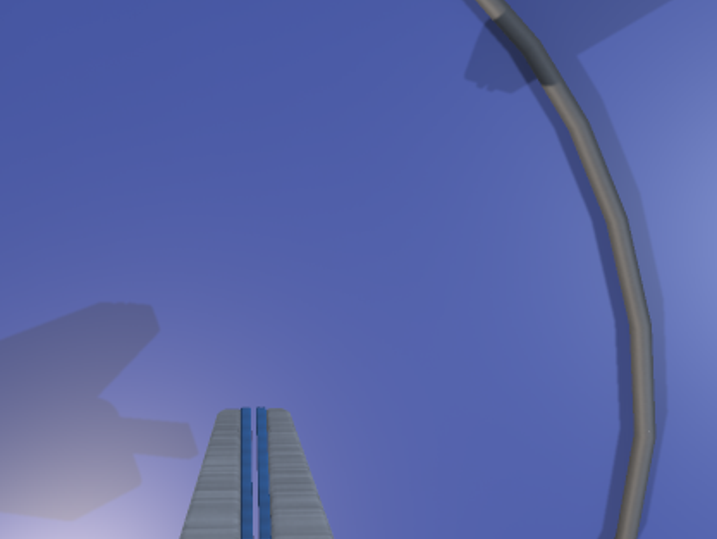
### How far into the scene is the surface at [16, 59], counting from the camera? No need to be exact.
16cm.

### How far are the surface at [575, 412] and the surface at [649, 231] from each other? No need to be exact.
5cm.

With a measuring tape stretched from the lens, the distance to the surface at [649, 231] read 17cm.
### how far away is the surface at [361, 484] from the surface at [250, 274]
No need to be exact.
7cm.

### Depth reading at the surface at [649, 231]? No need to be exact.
17cm.

